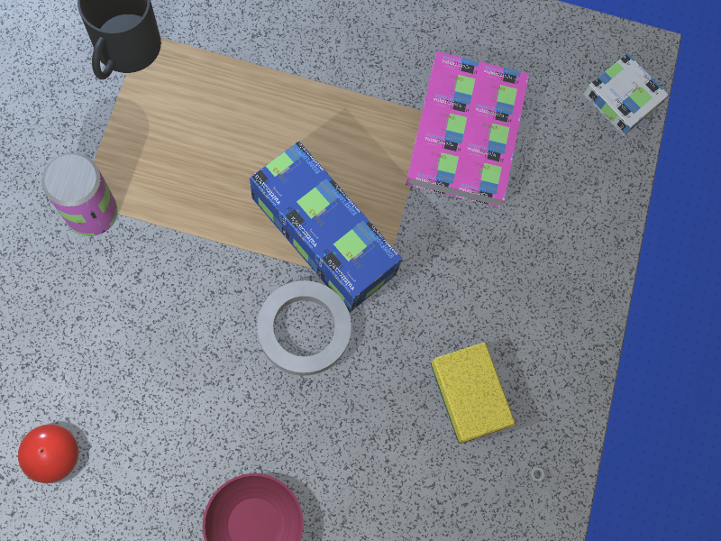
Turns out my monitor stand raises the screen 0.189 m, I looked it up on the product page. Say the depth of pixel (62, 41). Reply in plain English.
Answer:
The depth of pixel (62, 41) is 1.272 m.
